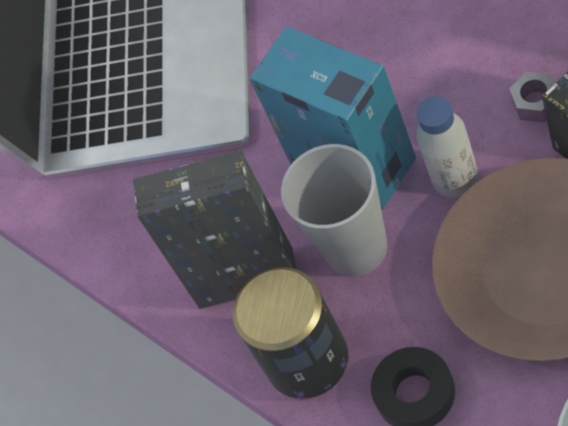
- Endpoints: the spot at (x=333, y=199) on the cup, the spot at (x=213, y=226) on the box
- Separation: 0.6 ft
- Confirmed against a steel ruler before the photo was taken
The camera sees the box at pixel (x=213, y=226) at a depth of 6.1 ft.
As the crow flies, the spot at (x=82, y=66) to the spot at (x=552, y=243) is 2.2 ft.
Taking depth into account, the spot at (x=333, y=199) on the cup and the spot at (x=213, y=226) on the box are 0.6 ft apart.
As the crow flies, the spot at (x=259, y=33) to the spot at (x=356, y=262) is 1.3 ft.
